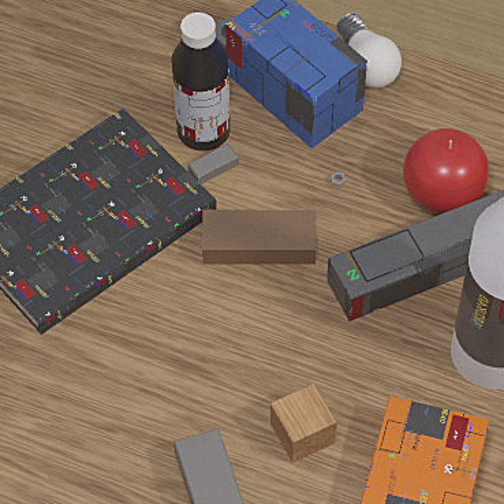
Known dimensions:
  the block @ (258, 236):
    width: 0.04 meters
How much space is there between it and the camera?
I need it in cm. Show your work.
Actual span ≈ 4.0 cm, as given
Edges: (258, 211), (258, 262)
Span in pixels = 262 − 211 = 51 px
Focal length ≈ 1640 px
Distance = focal length × actual span ÷ span in pixels = 1640 × 4.0 ÷ 51 = 128.6 cm
